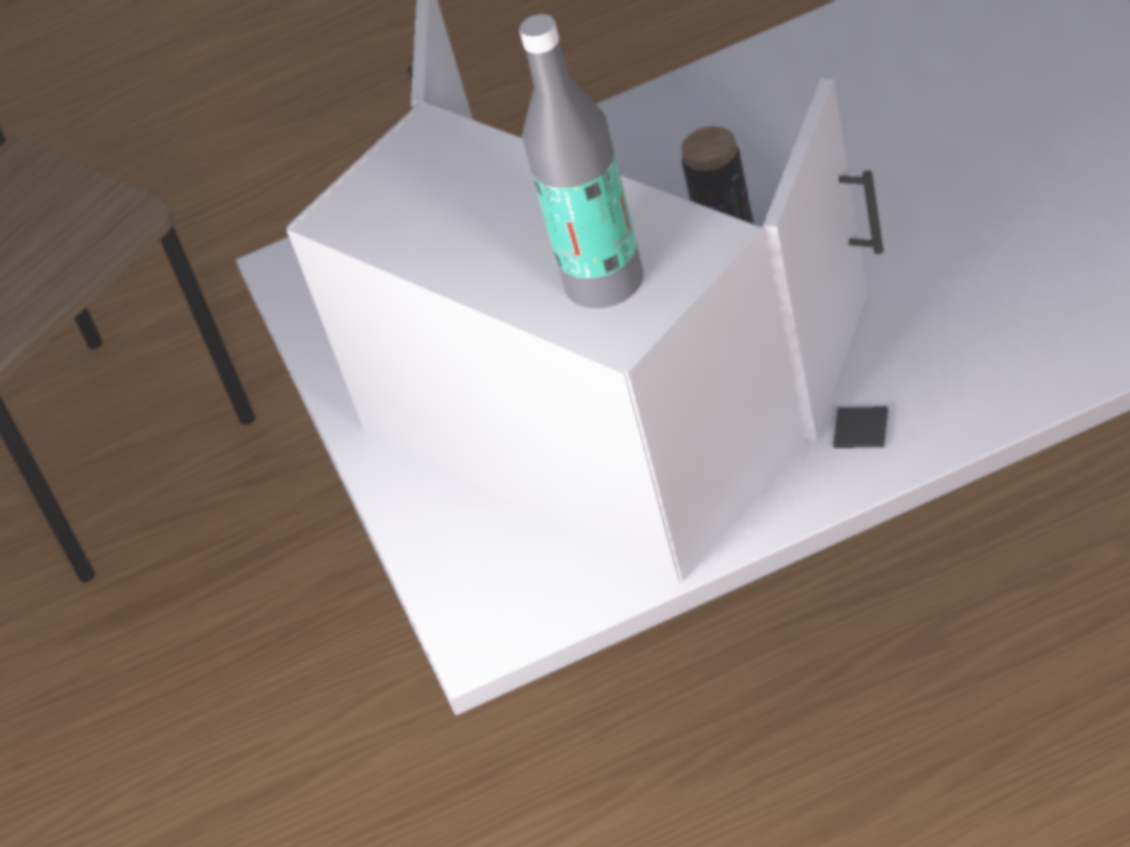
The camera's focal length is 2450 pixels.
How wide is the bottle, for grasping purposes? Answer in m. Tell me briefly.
Something like 0.07 meters.

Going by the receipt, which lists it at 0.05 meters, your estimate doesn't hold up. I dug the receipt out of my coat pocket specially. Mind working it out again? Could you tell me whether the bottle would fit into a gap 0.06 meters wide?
Yes.

